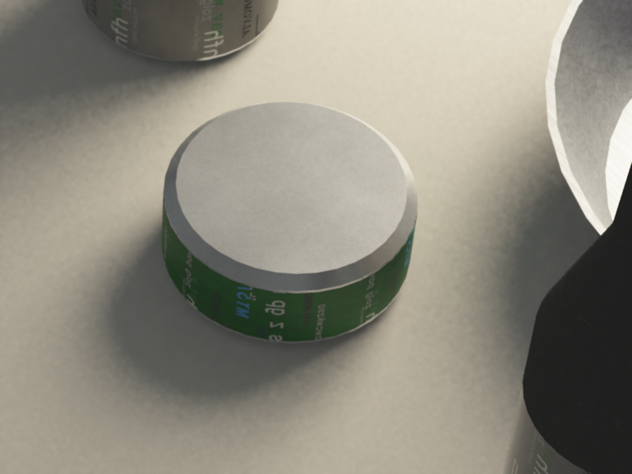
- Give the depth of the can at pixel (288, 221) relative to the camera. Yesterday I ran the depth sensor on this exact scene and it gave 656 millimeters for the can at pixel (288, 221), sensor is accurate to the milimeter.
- 656 millimeters
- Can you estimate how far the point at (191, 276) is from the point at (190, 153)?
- about 34 millimeters
